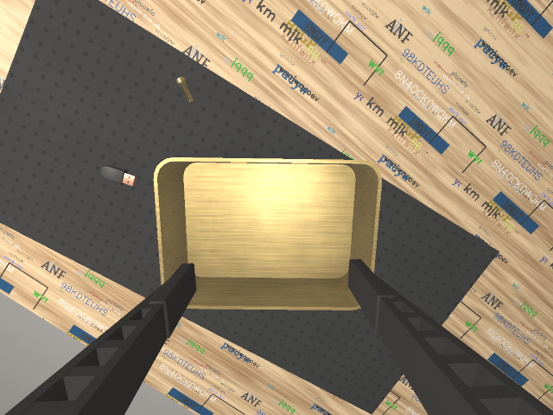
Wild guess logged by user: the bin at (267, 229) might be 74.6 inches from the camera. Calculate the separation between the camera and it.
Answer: 11 inches
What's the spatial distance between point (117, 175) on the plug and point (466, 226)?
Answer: 16.1 inches
